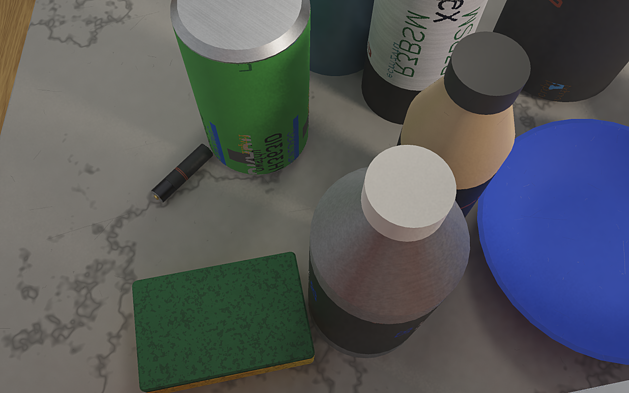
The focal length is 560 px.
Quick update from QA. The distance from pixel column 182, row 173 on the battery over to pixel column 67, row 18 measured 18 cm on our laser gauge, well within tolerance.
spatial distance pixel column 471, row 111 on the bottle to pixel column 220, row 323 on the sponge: 18.6 cm
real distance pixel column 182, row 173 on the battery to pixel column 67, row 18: 18 cm
